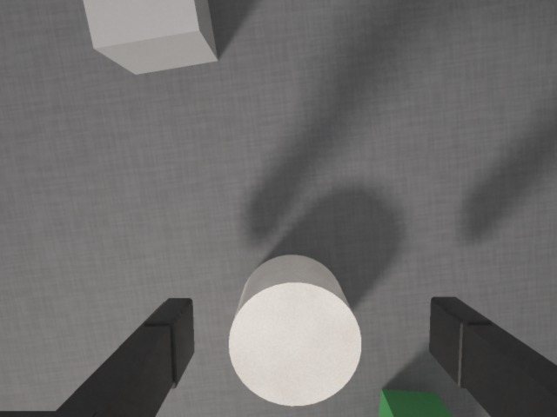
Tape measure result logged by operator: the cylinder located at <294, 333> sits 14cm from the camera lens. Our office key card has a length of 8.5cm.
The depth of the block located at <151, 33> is 12.9cm.
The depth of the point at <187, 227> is 17.8cm.
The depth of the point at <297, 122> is 17cm.
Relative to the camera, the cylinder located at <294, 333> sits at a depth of 14cm.
